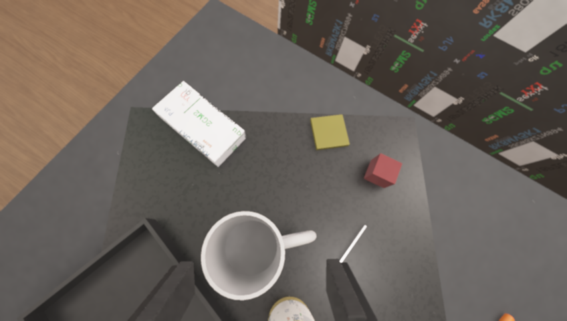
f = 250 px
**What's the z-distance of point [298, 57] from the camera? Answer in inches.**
15.2 in

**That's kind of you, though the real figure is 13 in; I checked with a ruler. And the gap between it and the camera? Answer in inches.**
13 in

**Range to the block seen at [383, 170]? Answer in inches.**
10.4 in

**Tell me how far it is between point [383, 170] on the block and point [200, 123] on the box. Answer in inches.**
8.1 in

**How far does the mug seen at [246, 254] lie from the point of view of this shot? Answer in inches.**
10 in

